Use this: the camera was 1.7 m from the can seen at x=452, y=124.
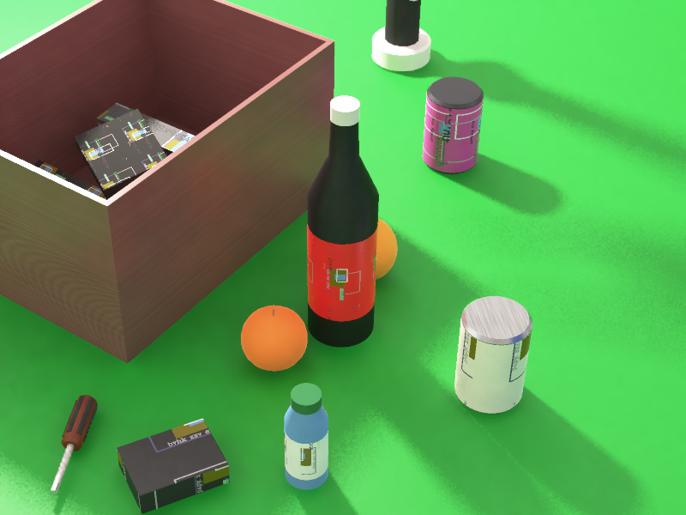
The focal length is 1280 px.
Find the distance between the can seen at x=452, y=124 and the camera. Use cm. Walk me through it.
Depth ~ 170.0 cm (as stated)
Answer: 170.0 cm
